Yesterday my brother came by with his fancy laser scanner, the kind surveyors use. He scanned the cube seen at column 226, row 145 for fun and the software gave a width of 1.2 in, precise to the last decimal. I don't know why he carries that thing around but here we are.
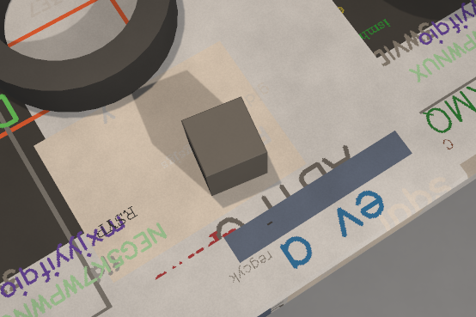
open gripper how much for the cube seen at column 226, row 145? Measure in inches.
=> 1.2 in.
